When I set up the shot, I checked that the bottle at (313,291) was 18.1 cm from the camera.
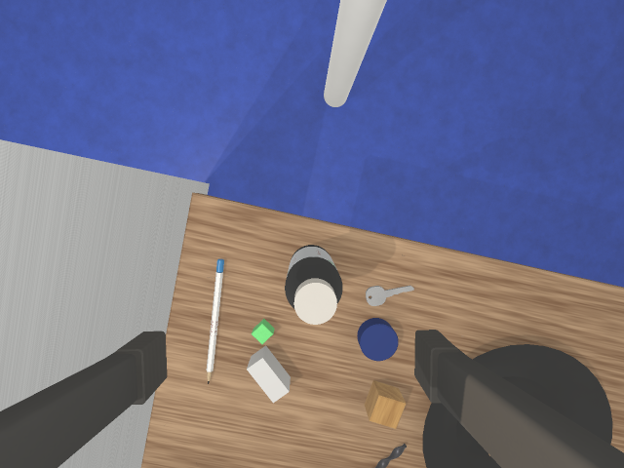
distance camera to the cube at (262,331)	28.3 cm
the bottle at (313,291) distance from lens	18.1 cm
